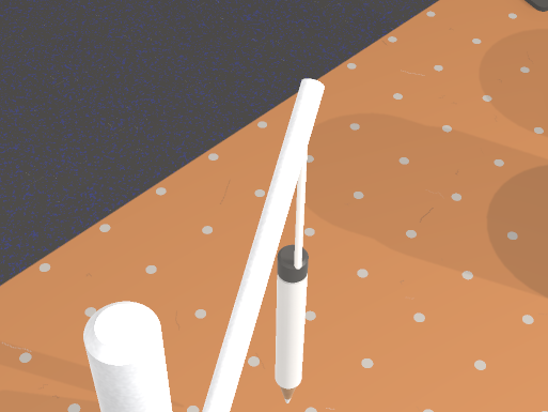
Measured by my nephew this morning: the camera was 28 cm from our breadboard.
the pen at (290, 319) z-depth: 34.2 cm.
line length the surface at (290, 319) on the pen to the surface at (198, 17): 145.1 cm.
